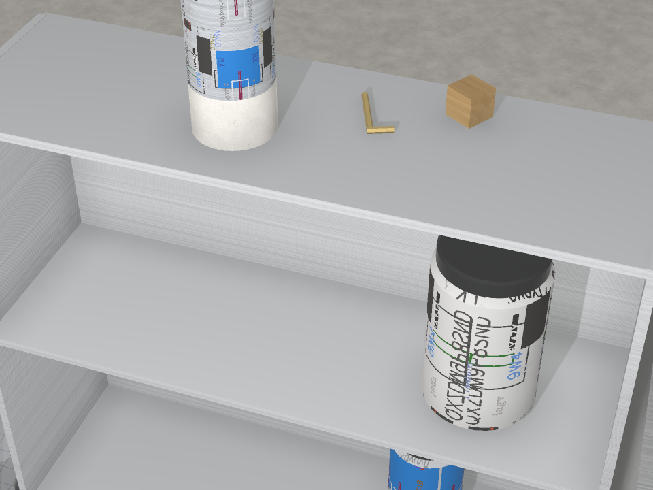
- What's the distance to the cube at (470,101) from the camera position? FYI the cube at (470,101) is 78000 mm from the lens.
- About 810 mm, going by the photo. Is 78000 mm a typo?
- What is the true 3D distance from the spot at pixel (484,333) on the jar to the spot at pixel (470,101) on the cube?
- About 160 mm apart.
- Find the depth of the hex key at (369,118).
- It's roughly 826 mm from the lens.
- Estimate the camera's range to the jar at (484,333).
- Close to 819 mm.
